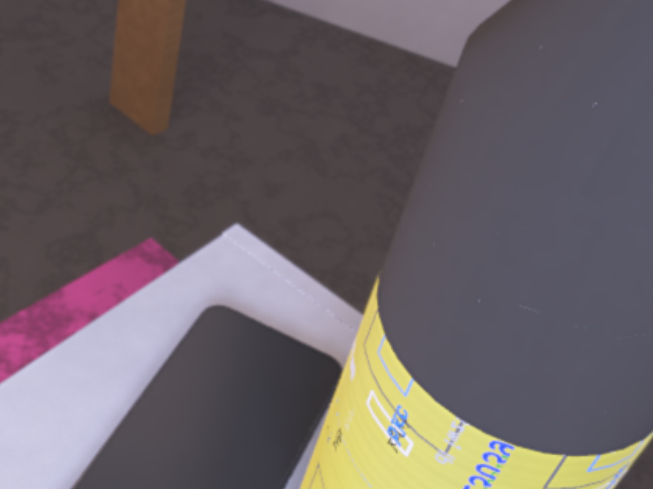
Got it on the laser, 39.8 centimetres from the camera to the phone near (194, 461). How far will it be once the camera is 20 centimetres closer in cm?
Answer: 19.8
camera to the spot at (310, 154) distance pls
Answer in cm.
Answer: 258.6
